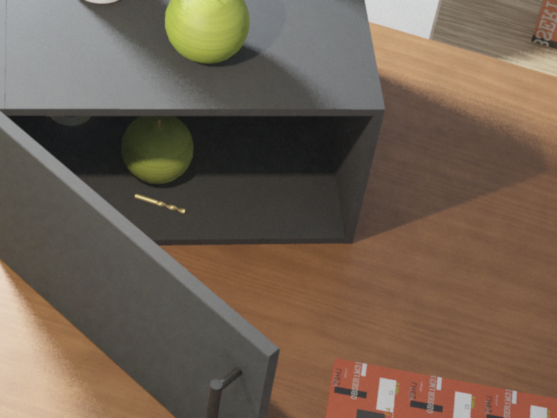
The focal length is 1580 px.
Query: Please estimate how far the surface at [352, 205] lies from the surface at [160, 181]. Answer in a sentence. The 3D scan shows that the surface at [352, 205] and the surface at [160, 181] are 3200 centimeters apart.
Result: About 21 centimeters, going by the photo. Is 3200 centimeters a typo?
